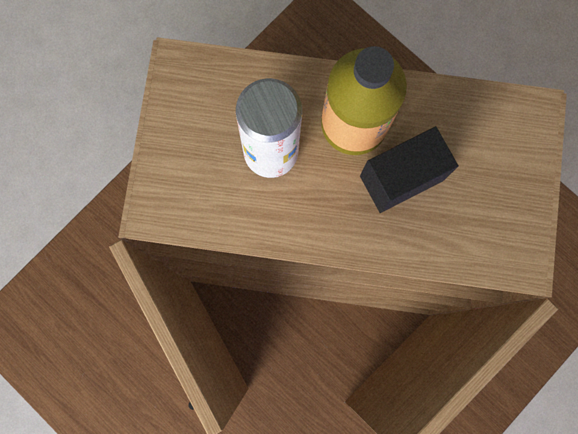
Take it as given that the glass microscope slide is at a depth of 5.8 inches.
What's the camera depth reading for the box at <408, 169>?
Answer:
Looks like 24.6 inches.
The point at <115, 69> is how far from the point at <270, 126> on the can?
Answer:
Somewhere around 71.8 inches.
